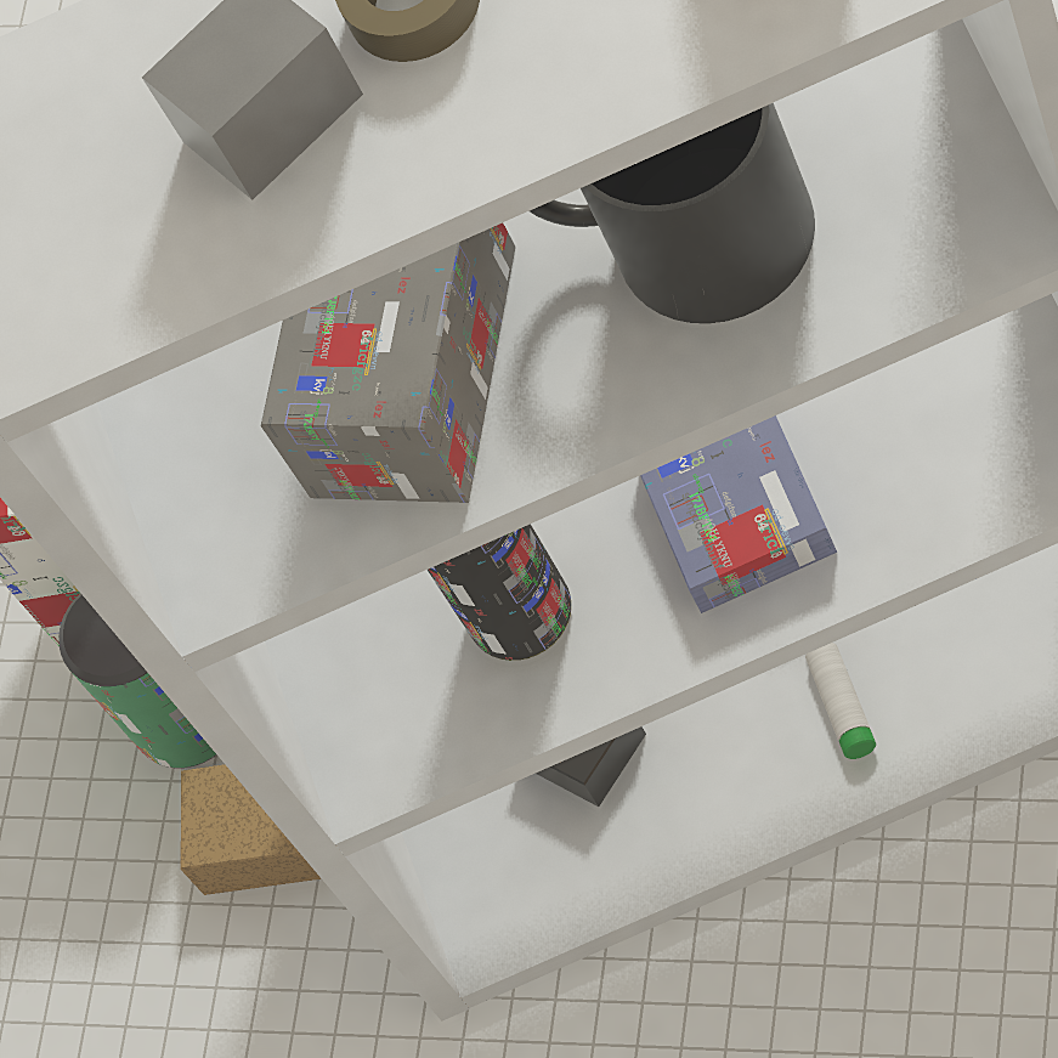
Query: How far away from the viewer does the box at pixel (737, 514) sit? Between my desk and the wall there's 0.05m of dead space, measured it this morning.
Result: Measured from the camera, the box at pixel (737, 514) is 1.95m away.
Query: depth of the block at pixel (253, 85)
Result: The camera is separated from the block at pixel (253, 85) by 1.54m.
